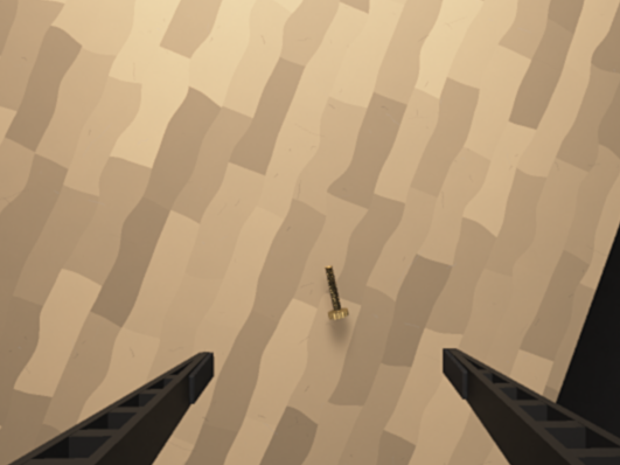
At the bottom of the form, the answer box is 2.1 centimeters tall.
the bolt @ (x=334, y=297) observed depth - 25 centimeters
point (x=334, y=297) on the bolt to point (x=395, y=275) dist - 5 centimeters
